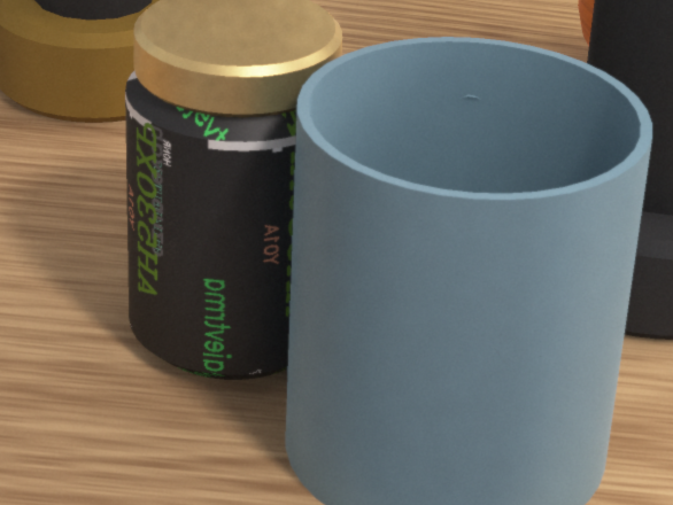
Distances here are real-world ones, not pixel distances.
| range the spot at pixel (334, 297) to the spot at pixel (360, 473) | 5 cm |
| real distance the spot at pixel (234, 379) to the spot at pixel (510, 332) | 11.8 cm |
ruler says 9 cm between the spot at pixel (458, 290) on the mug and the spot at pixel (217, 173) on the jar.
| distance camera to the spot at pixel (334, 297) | 47.7 cm |
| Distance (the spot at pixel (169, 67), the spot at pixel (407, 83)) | 6.5 cm |
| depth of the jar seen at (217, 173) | 51.7 cm |
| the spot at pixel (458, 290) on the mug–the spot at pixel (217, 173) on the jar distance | 9 cm |
